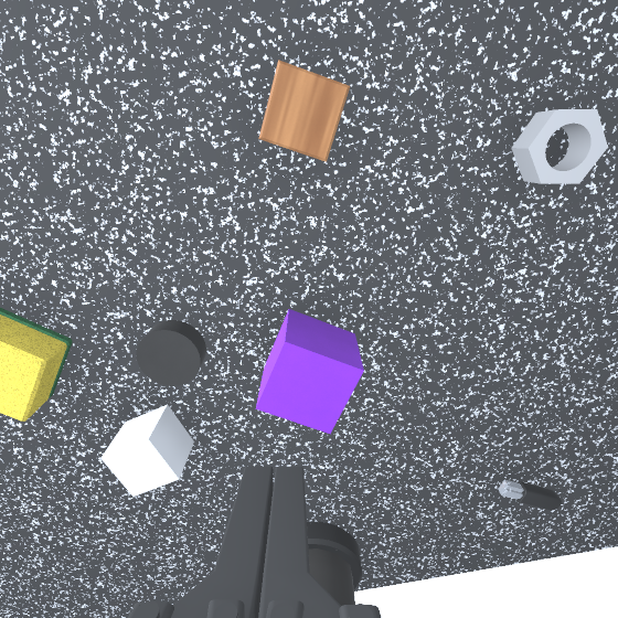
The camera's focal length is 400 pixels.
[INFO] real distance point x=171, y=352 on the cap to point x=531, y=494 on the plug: 30.9 centimetres
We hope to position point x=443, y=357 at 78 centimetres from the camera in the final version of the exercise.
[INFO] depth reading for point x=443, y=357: 29.5 centimetres
